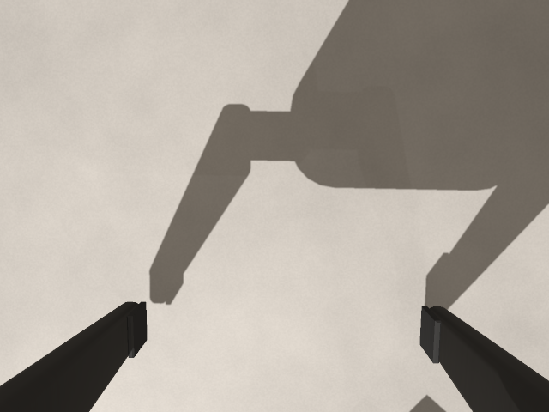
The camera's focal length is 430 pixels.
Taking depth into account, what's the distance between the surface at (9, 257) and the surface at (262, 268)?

I'd say 9.6 cm.

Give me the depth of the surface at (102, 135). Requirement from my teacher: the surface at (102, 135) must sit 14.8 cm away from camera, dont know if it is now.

Roughly 15.6 cm from the viewpoint.

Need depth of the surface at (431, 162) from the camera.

Estimated at 15.2 cm.

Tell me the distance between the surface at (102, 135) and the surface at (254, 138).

Roughly 5.5 cm.

